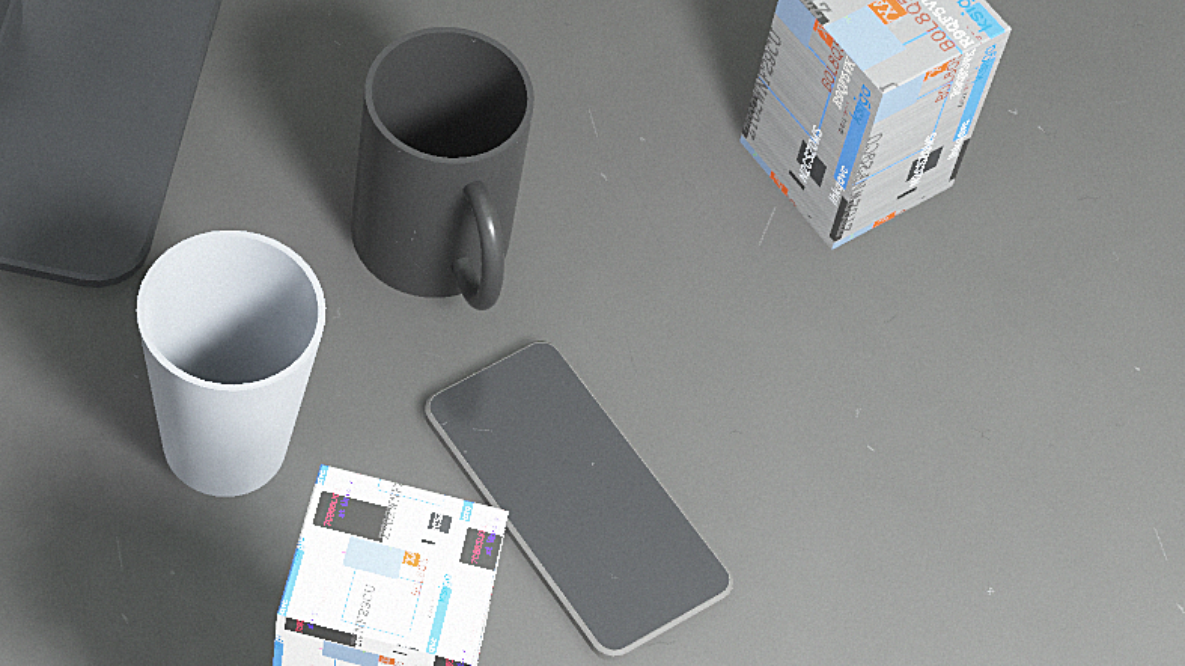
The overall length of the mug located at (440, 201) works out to 0.13 m.
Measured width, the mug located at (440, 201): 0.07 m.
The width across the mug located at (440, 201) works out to 0.07 m.
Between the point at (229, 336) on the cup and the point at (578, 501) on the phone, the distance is 0.16 m.
